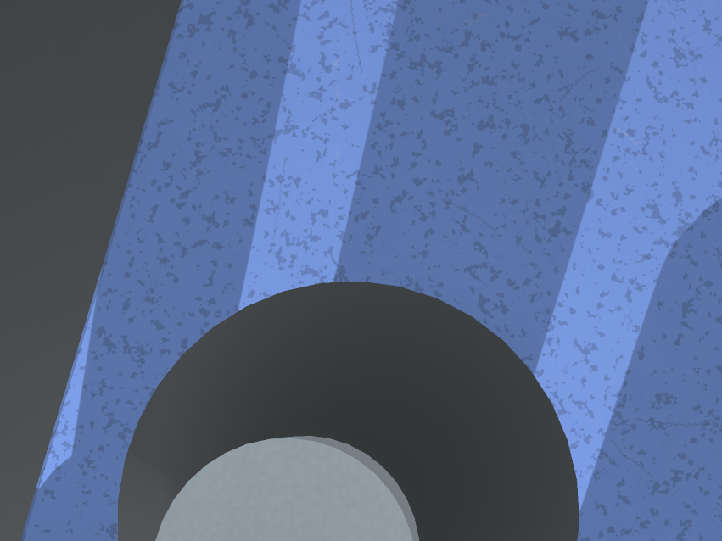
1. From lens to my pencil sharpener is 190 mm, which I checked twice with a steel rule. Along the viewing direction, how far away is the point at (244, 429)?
147 mm
